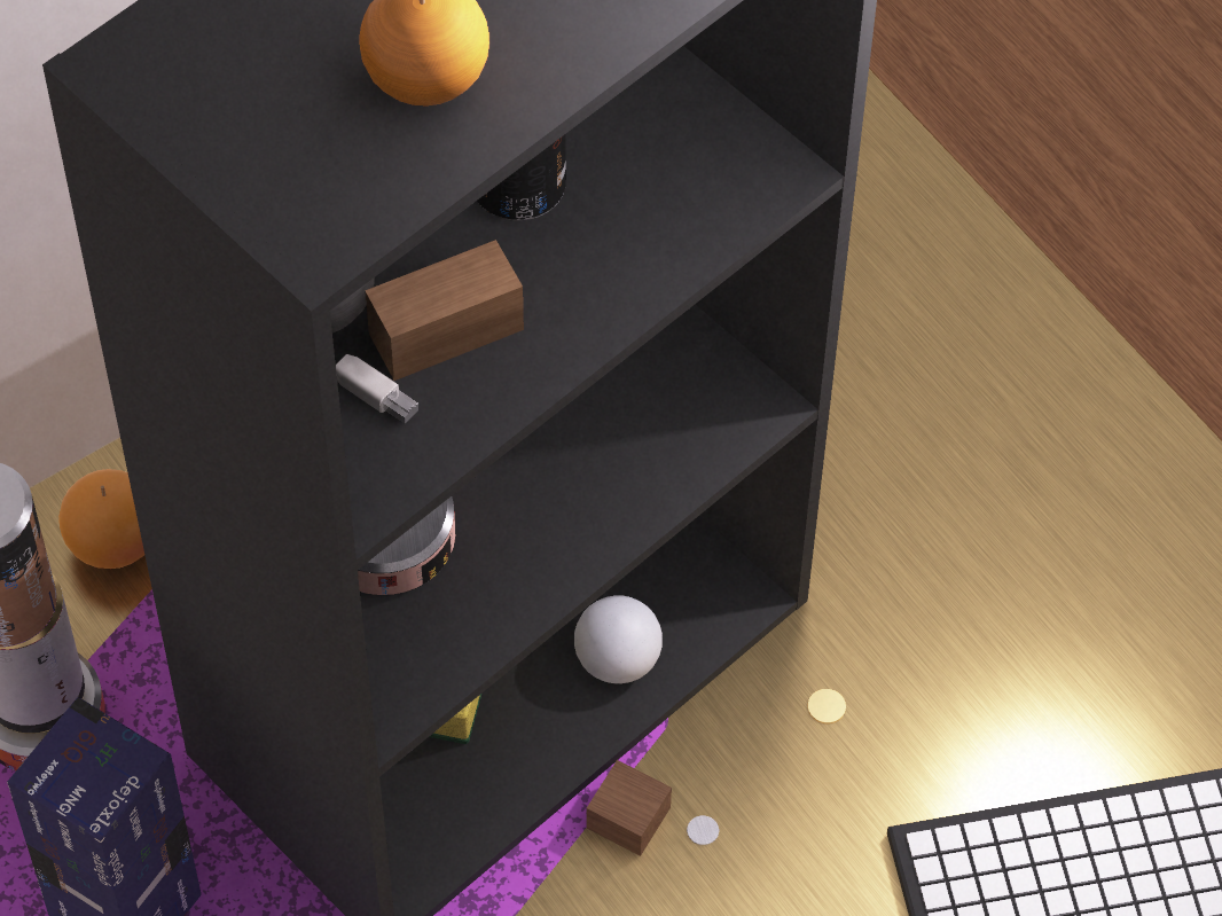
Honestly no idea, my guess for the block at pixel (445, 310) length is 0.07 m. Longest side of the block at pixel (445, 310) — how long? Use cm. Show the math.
Distance ≈ 183.2 cm
Endpoints: (371, 339), (518, 280)
Span in pixels = √((518 − 371)² + (339 − 280)²) = 158 px
Focal length ≈ 3440 px
Real span = distance × span in pixels ÷ focal length = 183.2 × 158 ÷ 3440 = 8.4 cm
